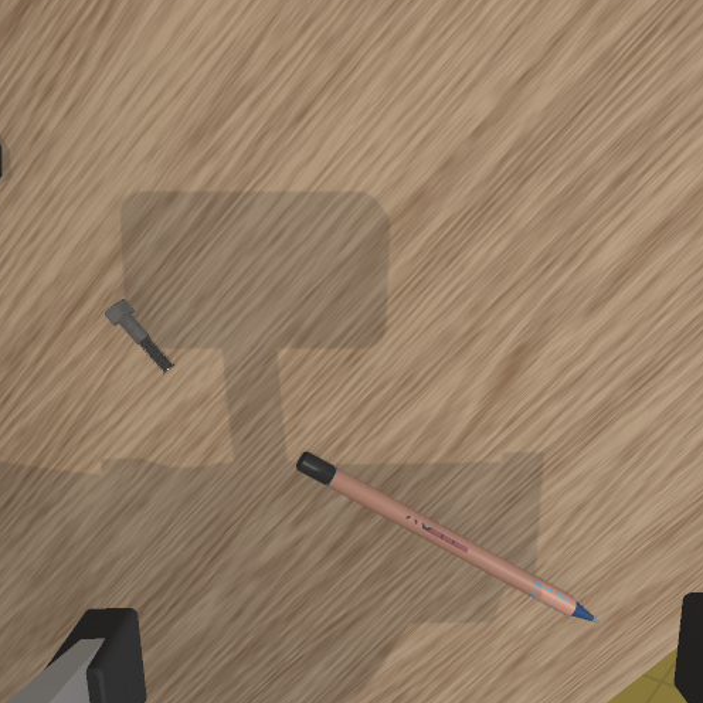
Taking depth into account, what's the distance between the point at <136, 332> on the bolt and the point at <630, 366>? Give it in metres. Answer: roughly 0.163 m
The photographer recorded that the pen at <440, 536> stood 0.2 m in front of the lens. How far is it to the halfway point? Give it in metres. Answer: 0.1 m
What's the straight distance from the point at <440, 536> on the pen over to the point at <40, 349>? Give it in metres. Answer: roughly 0.154 m
